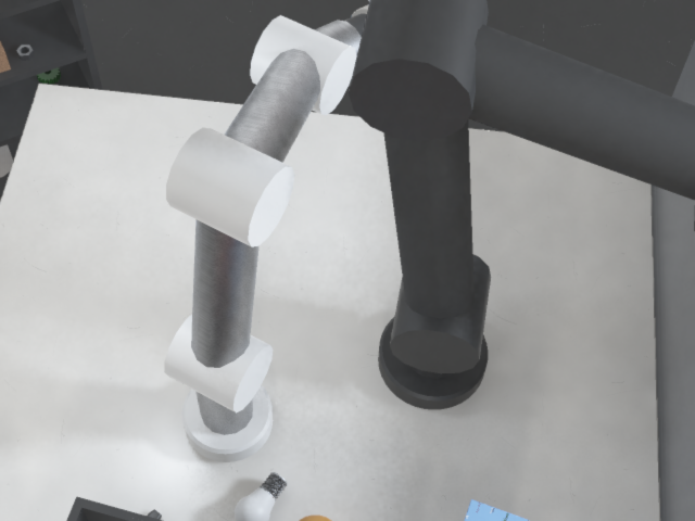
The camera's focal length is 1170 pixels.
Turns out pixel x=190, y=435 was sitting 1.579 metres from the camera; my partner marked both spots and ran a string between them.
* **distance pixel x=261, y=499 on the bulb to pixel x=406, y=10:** 0.724 metres
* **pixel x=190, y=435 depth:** 1.579 metres
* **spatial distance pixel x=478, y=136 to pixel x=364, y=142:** 0.187 metres
